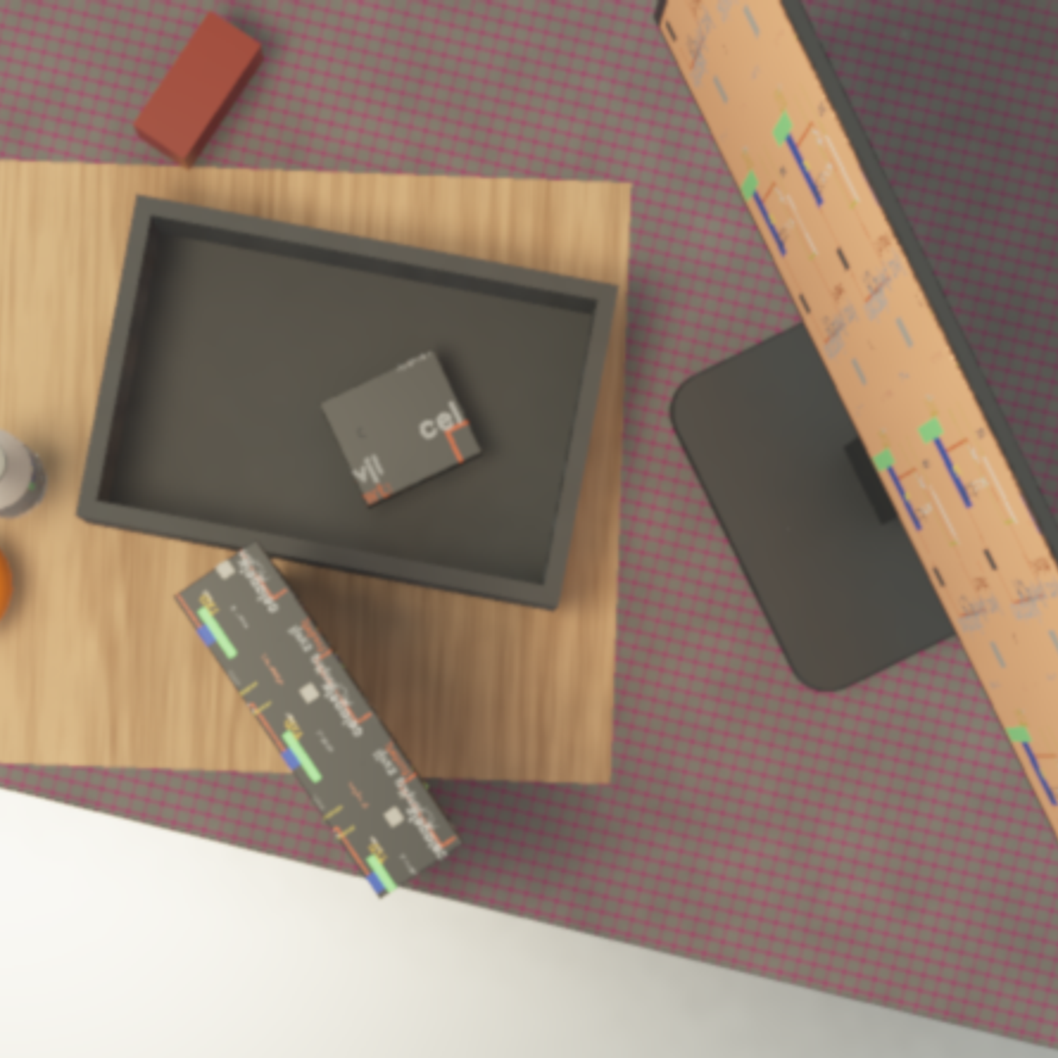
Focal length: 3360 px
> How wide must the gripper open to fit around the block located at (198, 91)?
0.05 m
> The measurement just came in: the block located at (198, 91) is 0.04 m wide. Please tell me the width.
0.04 m
